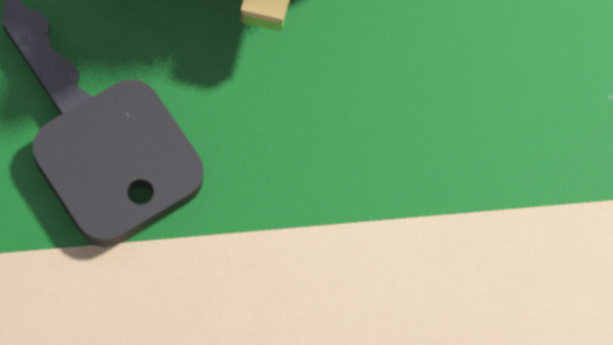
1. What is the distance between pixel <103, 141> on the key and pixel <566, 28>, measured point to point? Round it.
7 cm
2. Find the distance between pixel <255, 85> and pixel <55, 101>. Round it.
3 cm
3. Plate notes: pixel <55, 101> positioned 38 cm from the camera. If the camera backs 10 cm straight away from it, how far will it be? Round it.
48 cm
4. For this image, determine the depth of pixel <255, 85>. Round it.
39 cm
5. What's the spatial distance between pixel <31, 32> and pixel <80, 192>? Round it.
3 cm
